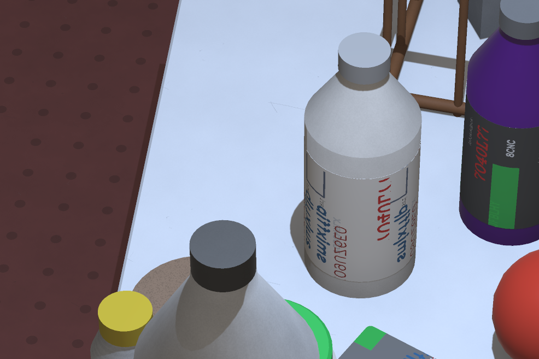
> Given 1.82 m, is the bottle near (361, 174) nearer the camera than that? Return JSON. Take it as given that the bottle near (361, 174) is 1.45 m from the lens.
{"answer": true}
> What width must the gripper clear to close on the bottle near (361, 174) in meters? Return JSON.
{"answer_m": 0.07}
